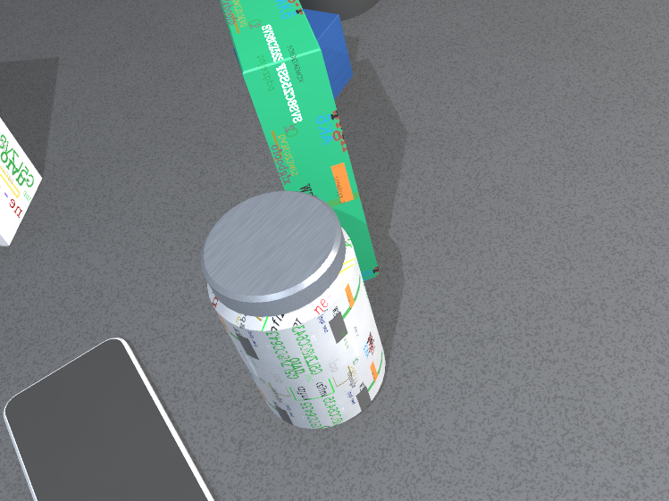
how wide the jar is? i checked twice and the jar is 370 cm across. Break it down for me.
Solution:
370 cm can't be right, so I'll go by the picture.
Distance from the camera ~ 35.9 cm
Edges: (233, 342), (362, 277)
Apparent span = sqrt((362 - 233)**2 + (342 - 277)**2) = 144 px
Focal length ~ 760 px
True span = distance from the camera * apparent span / focal length = 35.9 * 144 / 760 = 6.8 cm
